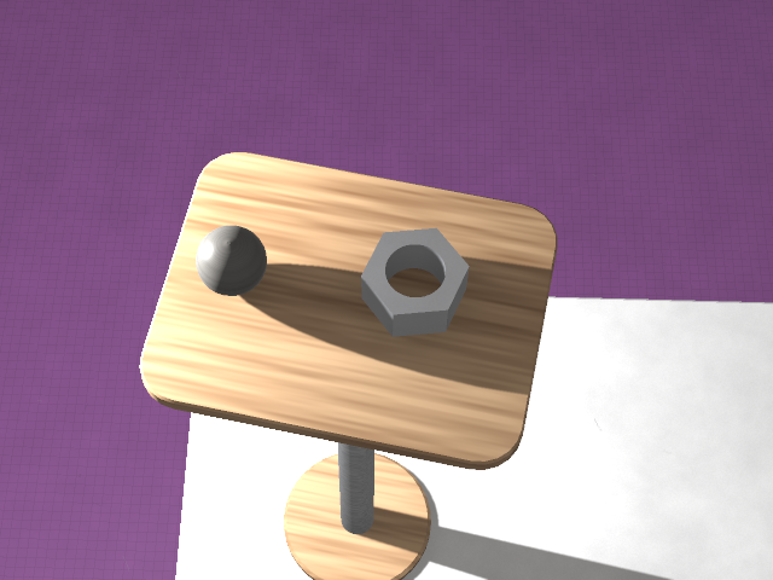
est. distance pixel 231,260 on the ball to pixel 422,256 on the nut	0.08 metres
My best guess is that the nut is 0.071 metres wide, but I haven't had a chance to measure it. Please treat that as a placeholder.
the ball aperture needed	0.028 metres
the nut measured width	0.043 metres
